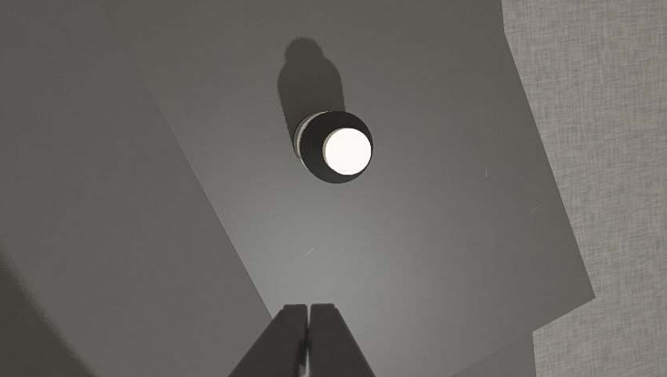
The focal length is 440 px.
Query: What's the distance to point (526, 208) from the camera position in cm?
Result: about 45.6 centimeters
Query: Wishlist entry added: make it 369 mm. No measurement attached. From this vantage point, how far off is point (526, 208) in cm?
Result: about 45.6 centimeters
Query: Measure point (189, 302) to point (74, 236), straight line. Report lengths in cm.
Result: about 11.7 centimeters
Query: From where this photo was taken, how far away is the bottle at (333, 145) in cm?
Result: about 28.3 centimeters
